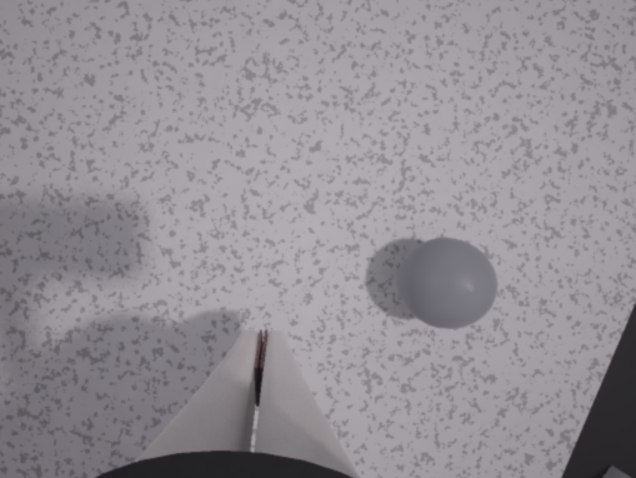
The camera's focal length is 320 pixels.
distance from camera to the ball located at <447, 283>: 12.8 centimeters.
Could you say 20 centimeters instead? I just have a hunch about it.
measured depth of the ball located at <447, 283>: 12.8 centimeters.
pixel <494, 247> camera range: 17.2 centimeters.
